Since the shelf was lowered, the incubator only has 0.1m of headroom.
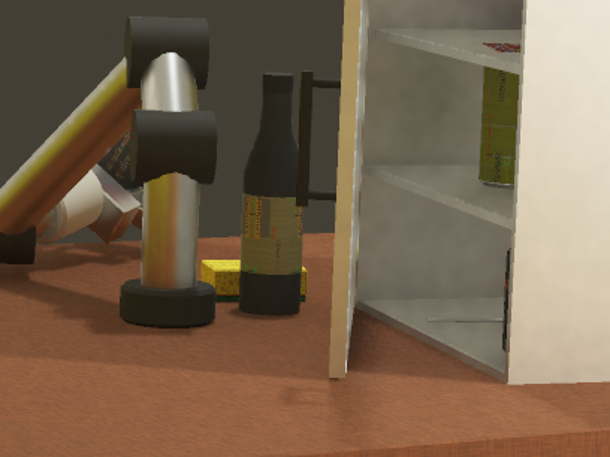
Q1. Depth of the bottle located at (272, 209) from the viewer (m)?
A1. Roughly 2.89m

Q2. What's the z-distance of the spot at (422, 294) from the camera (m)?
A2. Roughly 2.99m

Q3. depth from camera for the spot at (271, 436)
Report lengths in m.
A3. Roughly 2.36m

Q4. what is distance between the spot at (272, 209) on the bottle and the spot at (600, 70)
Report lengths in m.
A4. Roughly 0.43m

